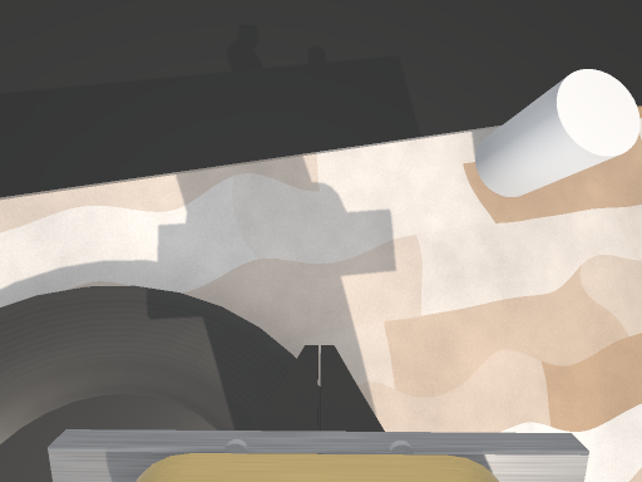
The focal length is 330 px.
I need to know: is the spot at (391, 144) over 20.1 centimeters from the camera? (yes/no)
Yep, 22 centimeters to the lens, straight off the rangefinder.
yes
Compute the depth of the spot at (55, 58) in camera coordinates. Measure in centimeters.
roughly 108.6 centimeters
